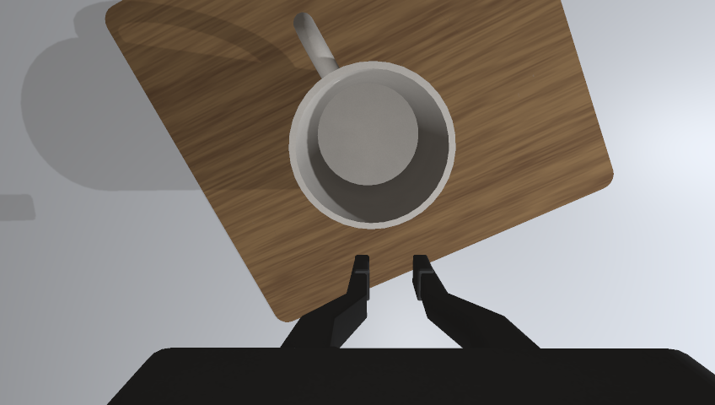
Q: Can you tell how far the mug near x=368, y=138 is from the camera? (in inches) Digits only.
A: 10
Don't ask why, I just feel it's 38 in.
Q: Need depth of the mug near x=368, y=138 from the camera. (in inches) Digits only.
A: 10
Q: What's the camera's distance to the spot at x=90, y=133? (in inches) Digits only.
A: 10
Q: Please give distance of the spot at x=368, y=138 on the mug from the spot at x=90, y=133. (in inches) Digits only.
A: 8
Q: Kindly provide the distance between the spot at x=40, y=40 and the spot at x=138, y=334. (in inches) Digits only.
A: 9
